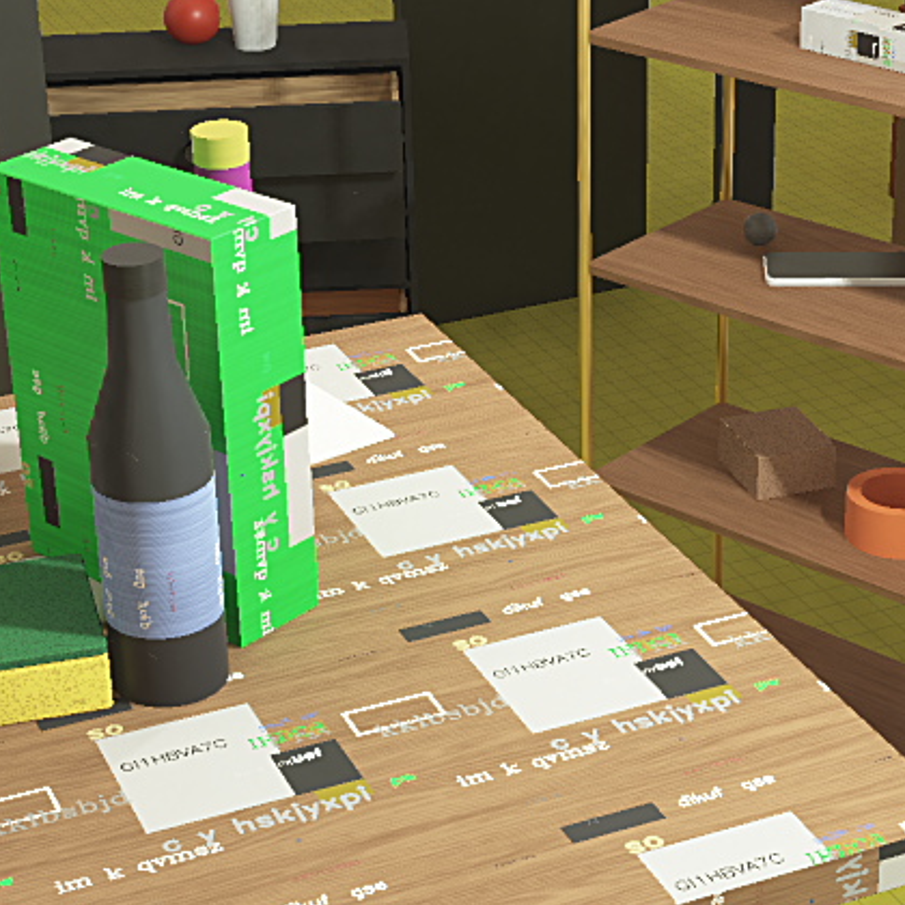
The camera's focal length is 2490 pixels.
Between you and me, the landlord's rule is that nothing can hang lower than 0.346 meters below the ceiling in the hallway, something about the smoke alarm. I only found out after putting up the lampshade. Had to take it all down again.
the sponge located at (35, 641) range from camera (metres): 1.23
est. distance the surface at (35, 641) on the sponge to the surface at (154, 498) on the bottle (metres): 0.103
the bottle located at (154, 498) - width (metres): 0.058
